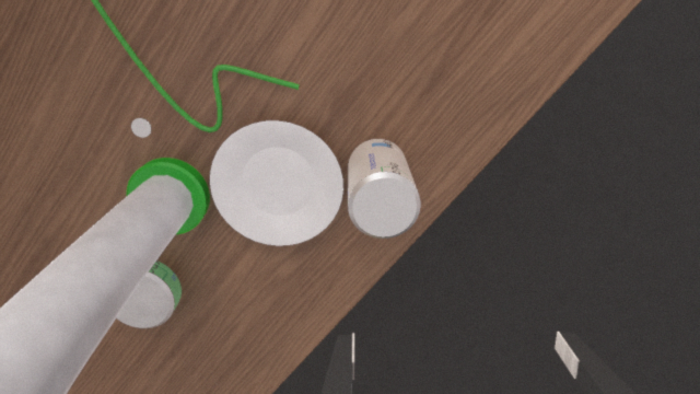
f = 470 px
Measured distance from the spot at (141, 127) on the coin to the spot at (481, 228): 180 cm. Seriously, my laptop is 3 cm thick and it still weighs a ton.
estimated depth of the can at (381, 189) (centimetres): 57
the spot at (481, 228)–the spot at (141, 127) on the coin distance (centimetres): 180
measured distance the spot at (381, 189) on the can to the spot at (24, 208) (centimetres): 60
